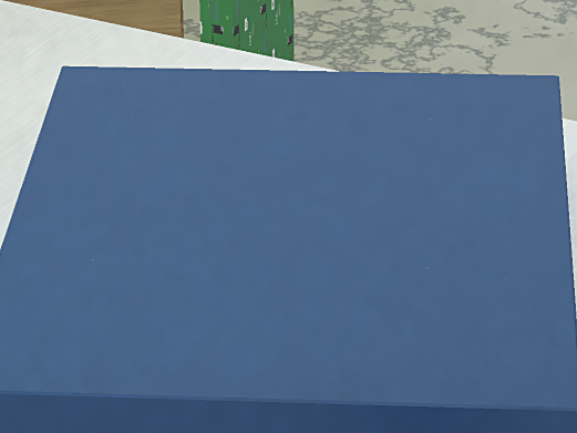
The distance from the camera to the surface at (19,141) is 102 cm.
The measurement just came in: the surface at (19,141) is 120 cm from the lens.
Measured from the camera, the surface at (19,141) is 120 cm away.
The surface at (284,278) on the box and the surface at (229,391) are 8.7 cm apart.
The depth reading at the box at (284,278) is 101.4 cm.
